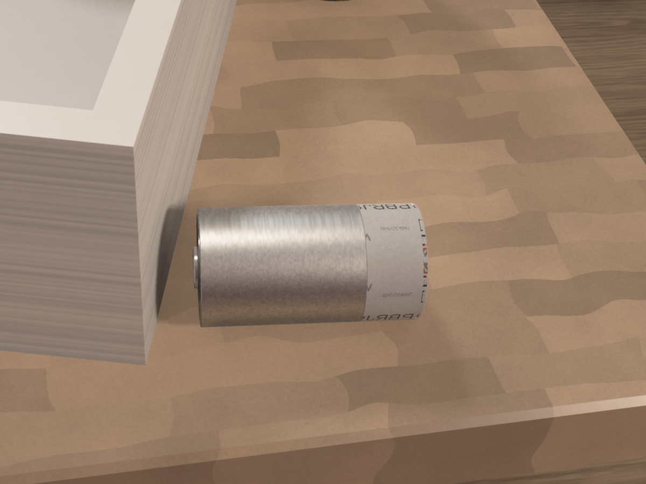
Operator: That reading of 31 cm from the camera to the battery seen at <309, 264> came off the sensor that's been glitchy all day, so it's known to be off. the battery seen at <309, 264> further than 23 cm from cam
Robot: Yes.
